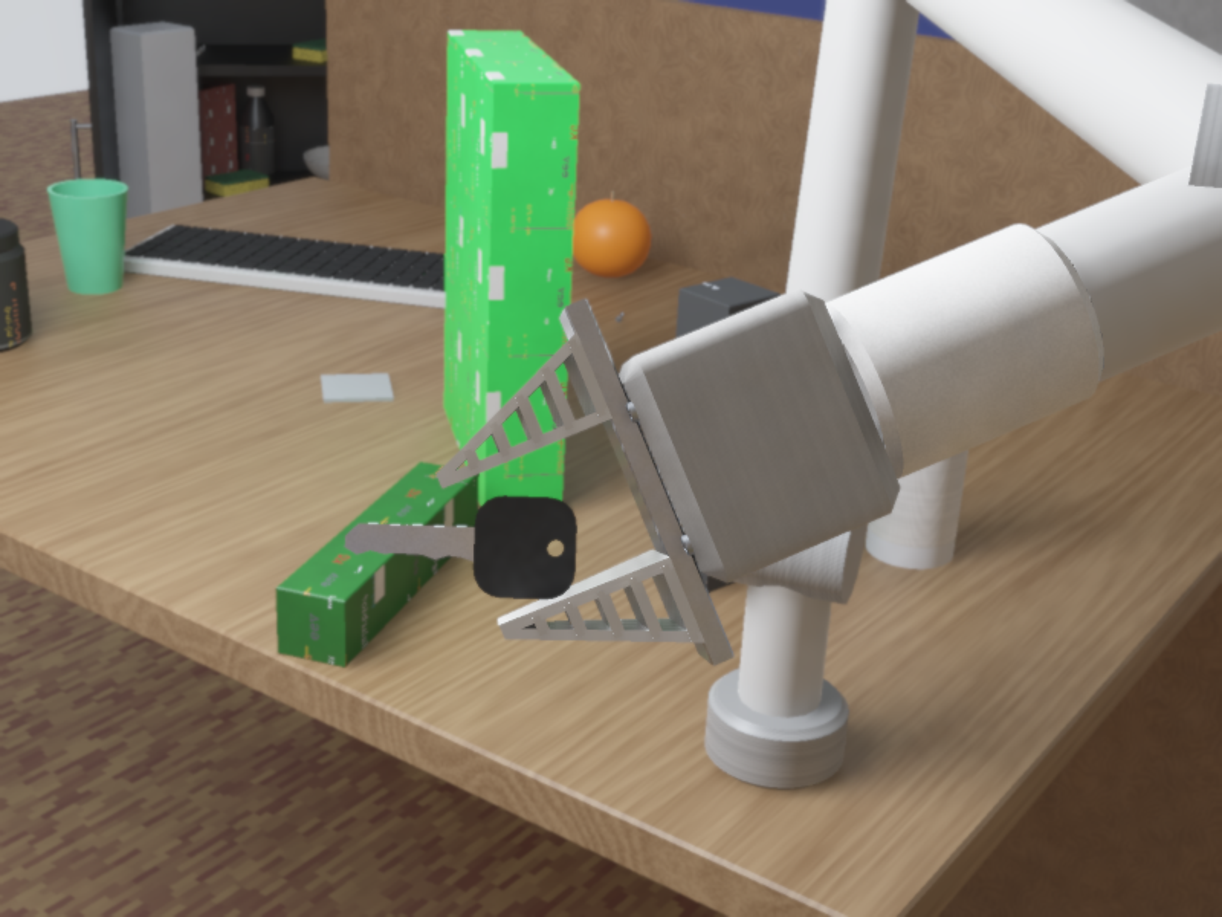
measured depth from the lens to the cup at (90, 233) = 1459 millimeters
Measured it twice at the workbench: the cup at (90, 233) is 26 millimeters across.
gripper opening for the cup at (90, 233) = 26 millimeters
